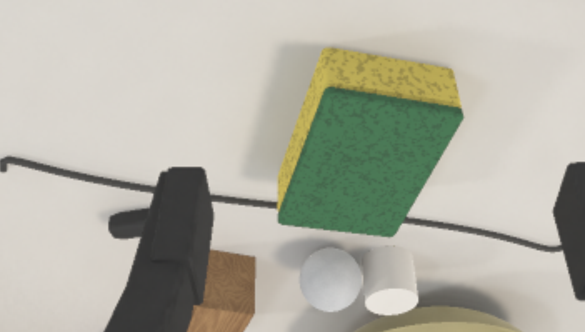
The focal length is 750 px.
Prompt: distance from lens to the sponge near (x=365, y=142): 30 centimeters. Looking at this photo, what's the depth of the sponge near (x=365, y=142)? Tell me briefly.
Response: In camera coordinates, the sponge near (x=365, y=142) has a depth of 30 centimeters.

